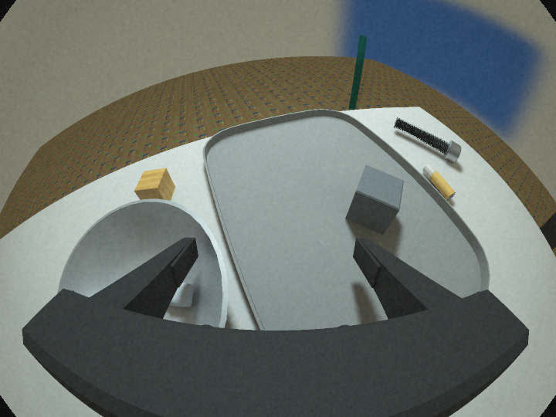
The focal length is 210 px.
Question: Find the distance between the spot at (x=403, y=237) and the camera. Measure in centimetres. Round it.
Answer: About 16 cm

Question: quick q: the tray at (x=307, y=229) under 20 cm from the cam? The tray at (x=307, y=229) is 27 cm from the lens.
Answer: No

